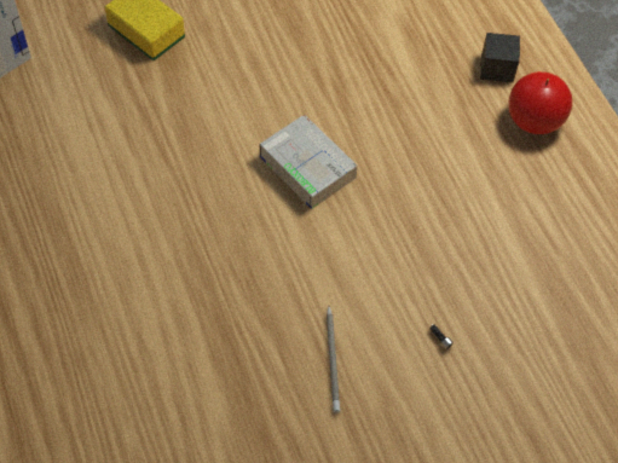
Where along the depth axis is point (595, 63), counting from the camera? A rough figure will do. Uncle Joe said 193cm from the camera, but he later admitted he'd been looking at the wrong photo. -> 228cm
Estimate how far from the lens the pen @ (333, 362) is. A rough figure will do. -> 117cm
